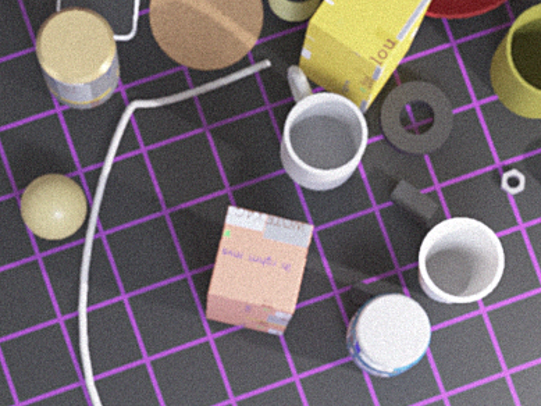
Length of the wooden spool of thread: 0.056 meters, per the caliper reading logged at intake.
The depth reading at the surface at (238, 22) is 2 meters.
